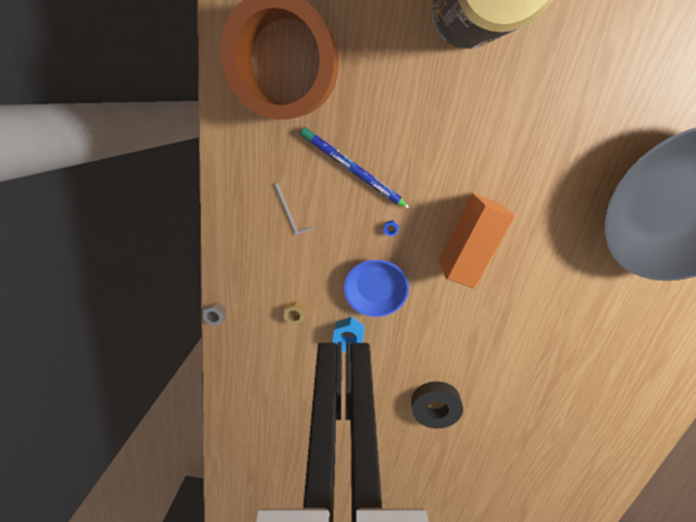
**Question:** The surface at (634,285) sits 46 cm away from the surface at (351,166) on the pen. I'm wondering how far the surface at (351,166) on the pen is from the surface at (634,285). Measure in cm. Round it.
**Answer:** 46

